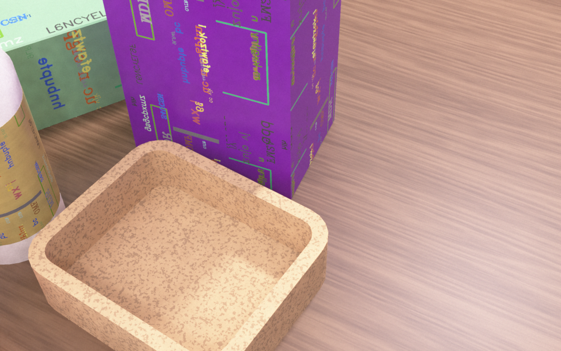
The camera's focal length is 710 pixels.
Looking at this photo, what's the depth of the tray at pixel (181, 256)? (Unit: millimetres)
It's roughly 346 mm from the lens.
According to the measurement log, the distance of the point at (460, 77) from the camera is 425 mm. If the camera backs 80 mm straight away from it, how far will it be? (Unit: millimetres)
It works out to 505 mm.
